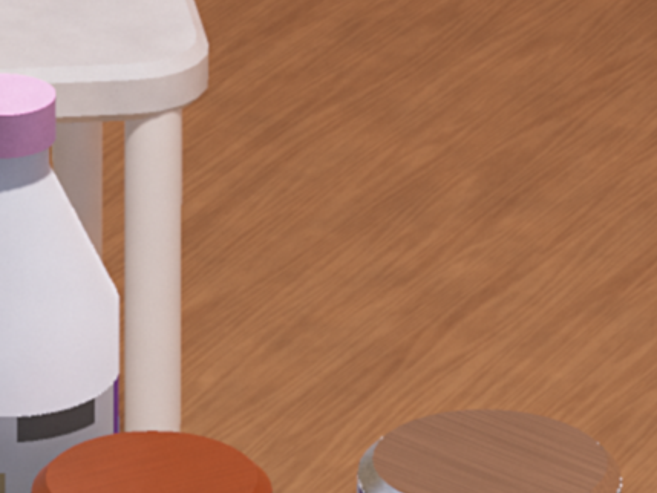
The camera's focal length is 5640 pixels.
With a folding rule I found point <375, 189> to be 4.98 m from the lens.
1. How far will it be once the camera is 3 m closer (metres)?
Going by the figure you gave, it's 1.98 m.
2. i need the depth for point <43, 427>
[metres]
The depth is 2.08 m.
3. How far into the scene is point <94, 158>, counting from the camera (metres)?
The depth is 4.21 m.
